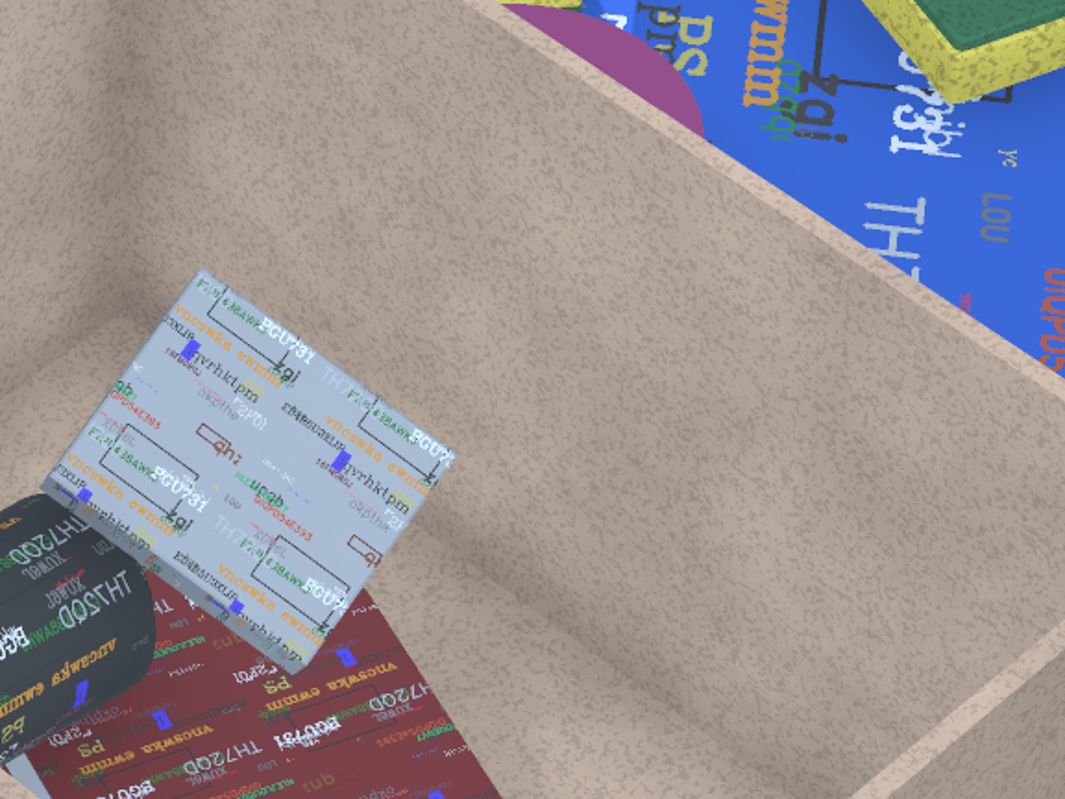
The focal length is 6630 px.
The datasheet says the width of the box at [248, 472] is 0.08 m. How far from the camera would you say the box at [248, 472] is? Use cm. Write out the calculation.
True size = 8.0 cm (given)
Edges: (120, 377), (376, 566)
Size in pixels = sqrt((376 - 120)^2 + (566 - 377)^2) = 318 px
Depth = focal length * true size / size in pixels = 6630 * 8.0 / 318 = 166.8 cm
